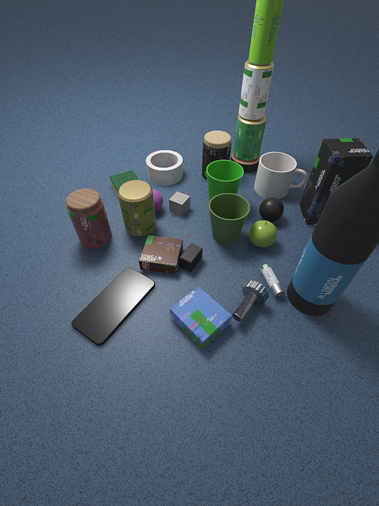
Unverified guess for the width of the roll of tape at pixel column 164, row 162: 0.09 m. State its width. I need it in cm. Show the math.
Depth ≈ 79.4 cm
Opposite edges: (146, 168), (182, 167)
Apparent span = √((182 - 146)² + (168 - 167)²) = 36 px
Focal length ≈ 300 px
Physical span = depth × apparent span / focal length = 79.4 × 36 / 300 = 9.5 cm
